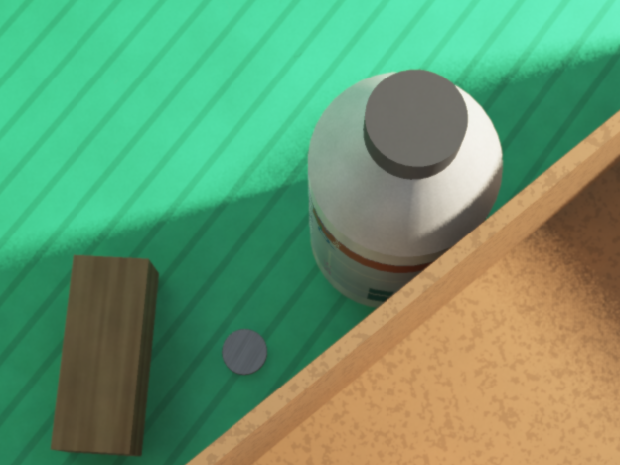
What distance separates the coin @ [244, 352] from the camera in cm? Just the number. 42.6
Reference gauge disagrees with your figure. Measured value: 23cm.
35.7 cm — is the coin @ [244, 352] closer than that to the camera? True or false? true
